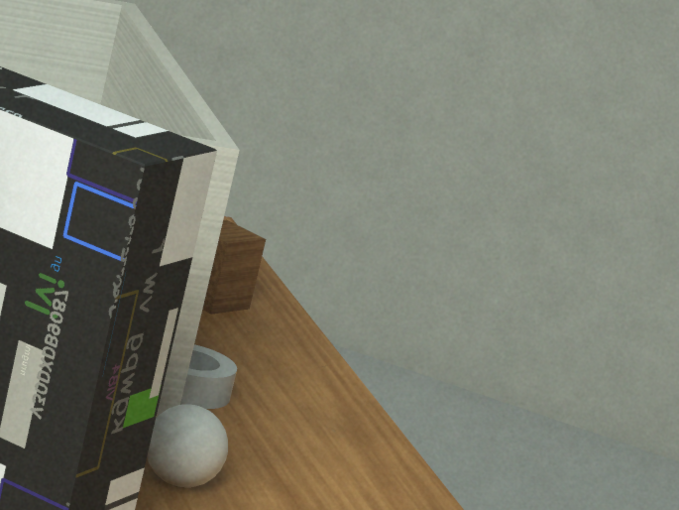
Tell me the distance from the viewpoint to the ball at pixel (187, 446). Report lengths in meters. 1.349 metres.
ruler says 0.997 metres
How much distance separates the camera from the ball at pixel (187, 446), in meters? 0.997 metres.
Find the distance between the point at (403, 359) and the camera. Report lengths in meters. 3.242 metres.
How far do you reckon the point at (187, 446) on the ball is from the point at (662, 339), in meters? 2.18 metres.
